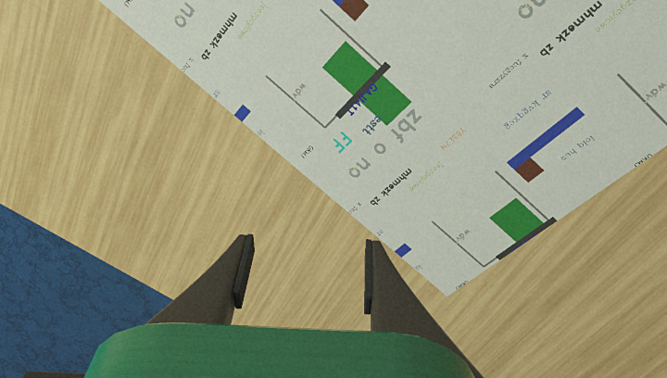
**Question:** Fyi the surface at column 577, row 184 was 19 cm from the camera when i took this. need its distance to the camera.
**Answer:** That's 19 cm.

